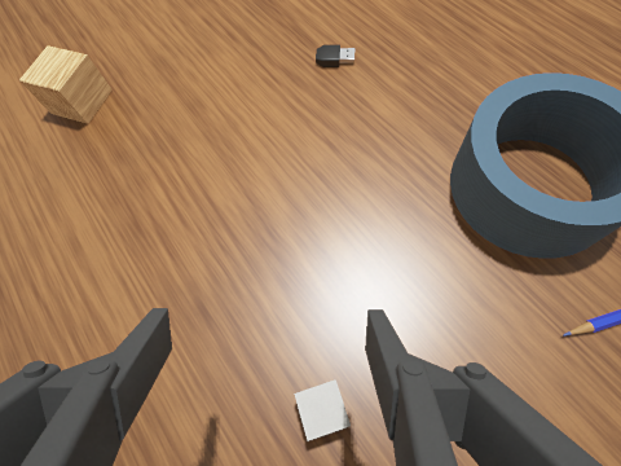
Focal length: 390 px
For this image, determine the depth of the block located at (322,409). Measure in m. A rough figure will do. 0.2 metres
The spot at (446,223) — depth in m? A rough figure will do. 0.26 metres
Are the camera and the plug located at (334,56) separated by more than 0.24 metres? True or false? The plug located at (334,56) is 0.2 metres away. false
